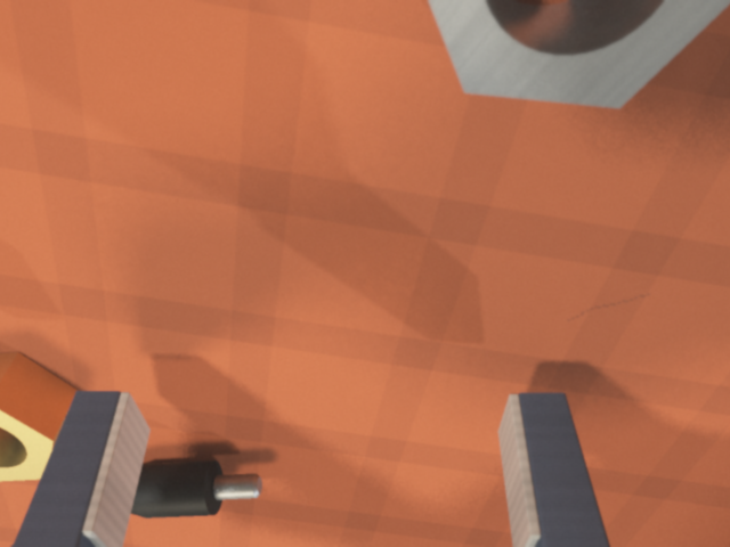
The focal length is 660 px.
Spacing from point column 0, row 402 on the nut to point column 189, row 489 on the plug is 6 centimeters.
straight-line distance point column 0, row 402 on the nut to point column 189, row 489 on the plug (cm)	6
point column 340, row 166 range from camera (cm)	14.1
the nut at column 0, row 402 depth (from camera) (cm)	17.3
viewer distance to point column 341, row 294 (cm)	16.5
